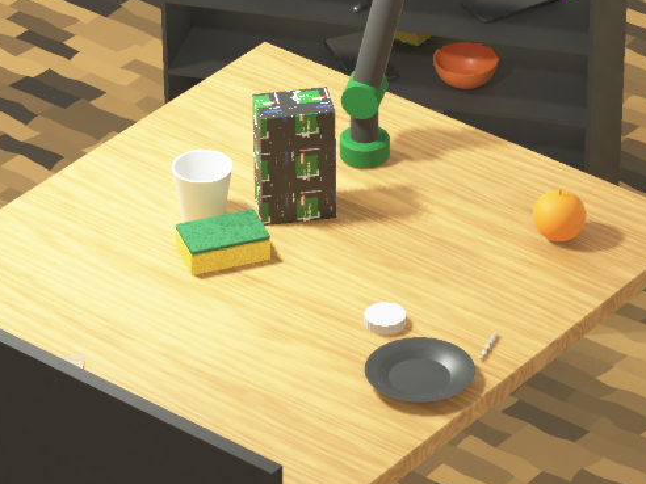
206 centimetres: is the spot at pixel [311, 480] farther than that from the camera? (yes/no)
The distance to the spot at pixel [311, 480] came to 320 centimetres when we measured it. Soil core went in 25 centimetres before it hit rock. yes
